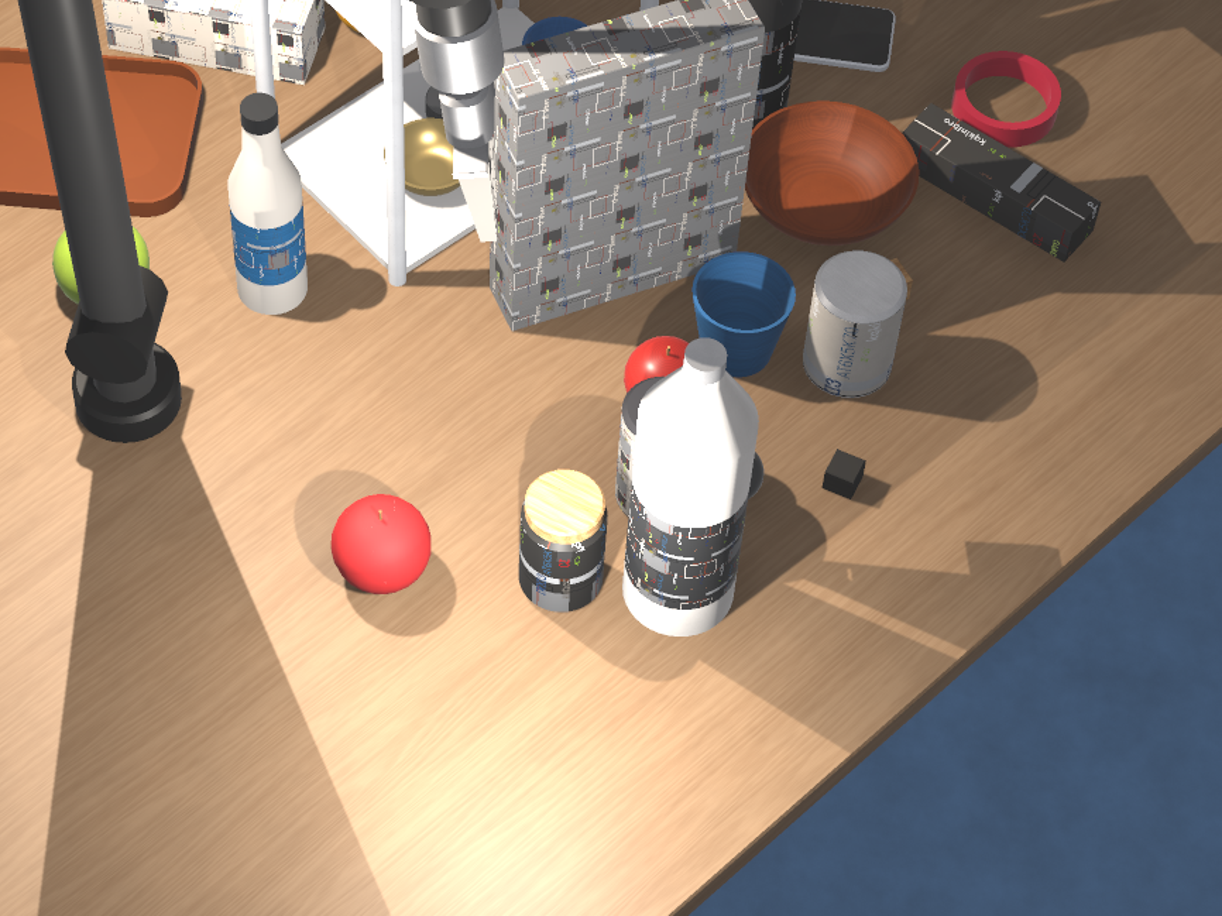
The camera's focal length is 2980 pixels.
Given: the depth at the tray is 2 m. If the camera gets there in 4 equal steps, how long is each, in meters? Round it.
0.5
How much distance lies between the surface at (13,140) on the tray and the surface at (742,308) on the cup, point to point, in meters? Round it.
0.5
